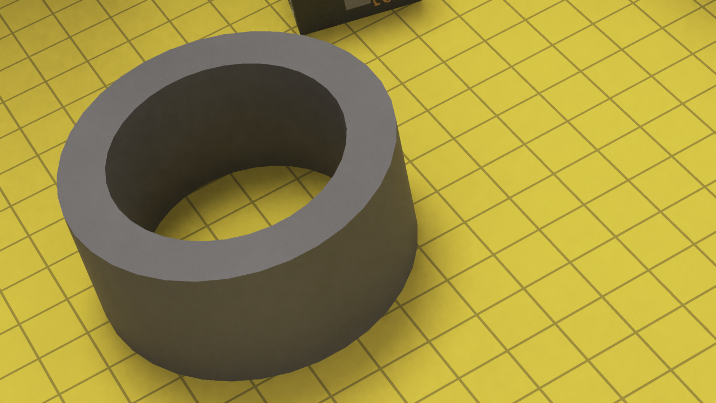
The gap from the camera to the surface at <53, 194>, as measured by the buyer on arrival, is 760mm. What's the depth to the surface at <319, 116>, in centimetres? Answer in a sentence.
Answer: It's 71cm away.
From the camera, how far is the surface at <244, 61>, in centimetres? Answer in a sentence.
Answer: The depth is 70.6cm.
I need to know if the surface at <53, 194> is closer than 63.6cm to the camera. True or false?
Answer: False.
